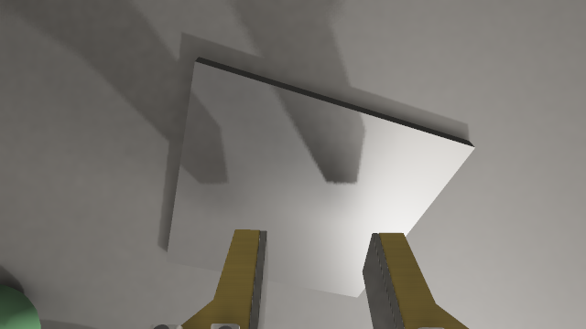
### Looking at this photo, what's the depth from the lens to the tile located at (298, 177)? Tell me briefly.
4.5in or so.

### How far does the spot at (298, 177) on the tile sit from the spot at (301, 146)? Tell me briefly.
That's roughly 0.5in.

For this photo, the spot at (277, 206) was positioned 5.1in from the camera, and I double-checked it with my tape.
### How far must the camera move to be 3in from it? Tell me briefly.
That comes to 2.1in.

